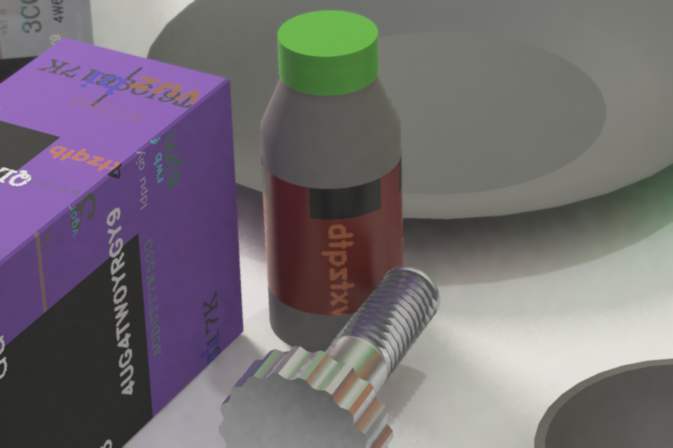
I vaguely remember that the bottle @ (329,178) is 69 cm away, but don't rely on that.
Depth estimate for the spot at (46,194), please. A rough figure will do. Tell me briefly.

70 cm from the camera.

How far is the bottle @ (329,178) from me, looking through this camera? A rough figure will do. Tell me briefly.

76 cm.

